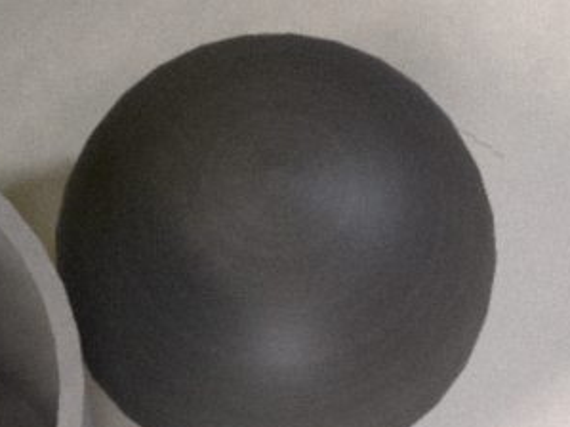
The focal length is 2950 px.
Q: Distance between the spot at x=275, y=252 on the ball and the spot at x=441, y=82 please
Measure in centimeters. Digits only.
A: 8.8
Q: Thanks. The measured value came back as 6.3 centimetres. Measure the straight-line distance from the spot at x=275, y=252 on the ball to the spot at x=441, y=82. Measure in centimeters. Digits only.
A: 6.3
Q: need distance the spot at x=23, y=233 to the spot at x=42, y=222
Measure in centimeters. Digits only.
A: 7.7
